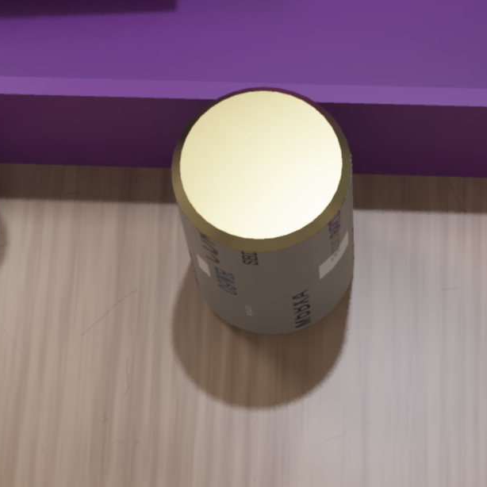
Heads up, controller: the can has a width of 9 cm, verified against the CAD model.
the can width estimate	9 cm.
